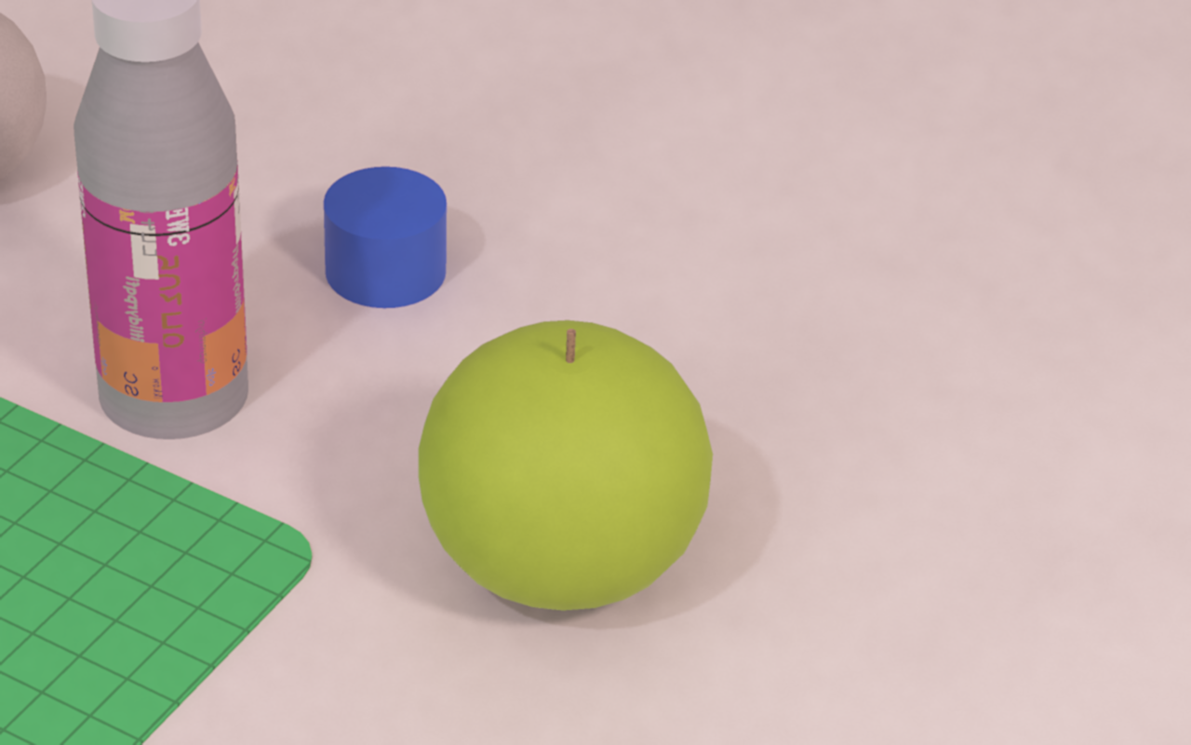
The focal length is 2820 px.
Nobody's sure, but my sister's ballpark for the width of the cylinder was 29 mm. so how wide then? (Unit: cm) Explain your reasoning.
Distance ≈ 90.9 cm
Edge pixels: (324, 237), (446, 237)
Apparent size = 446 - 324 = 122 px
Physical size = distance · apparent size / focal length = 90.9 · 122 / 2820 = 3.9 cm
